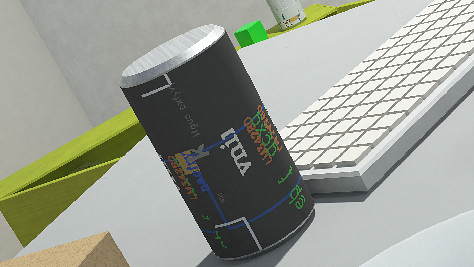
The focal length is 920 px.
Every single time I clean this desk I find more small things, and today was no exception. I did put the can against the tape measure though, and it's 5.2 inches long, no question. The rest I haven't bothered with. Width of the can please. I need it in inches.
Around 2.5 inches.

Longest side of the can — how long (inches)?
5.2 inches.

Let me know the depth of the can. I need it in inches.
Around 19.5 inches.

